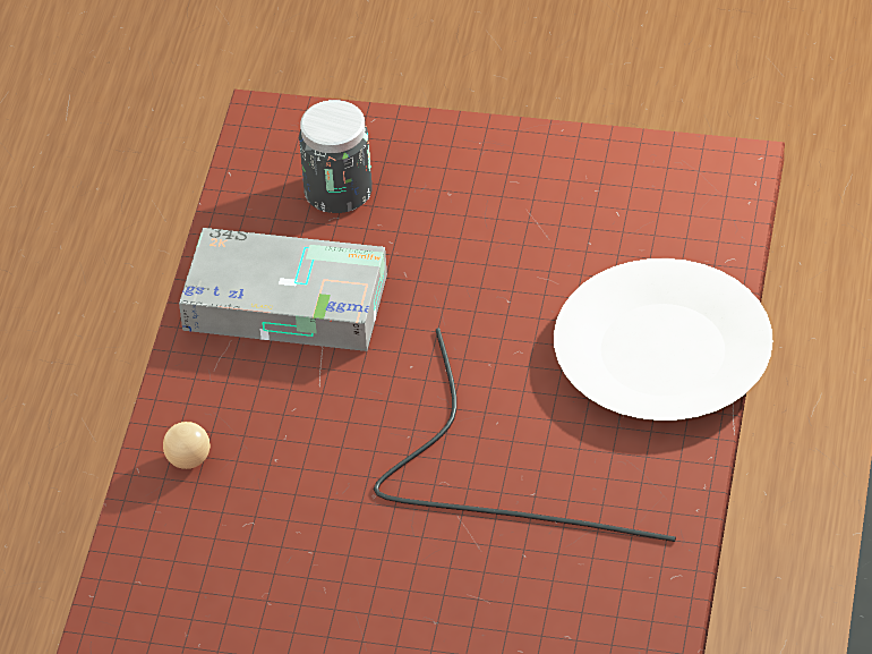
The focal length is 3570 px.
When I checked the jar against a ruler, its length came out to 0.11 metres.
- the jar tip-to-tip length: 0.11 metres
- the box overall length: 0.19 metres
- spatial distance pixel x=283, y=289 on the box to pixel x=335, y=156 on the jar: 0.15 metres
